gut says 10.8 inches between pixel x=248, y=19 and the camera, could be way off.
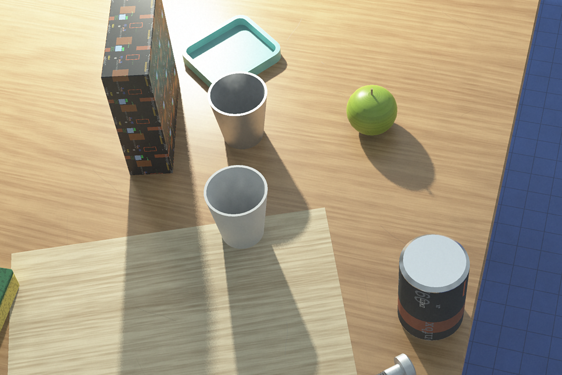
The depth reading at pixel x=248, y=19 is 58.7 inches.
